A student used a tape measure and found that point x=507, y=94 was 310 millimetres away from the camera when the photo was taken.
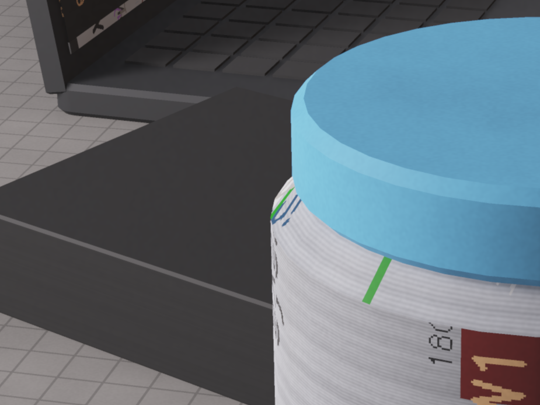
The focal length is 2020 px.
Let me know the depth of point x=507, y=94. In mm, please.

310 millimetres

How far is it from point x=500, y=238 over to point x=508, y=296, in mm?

9 millimetres

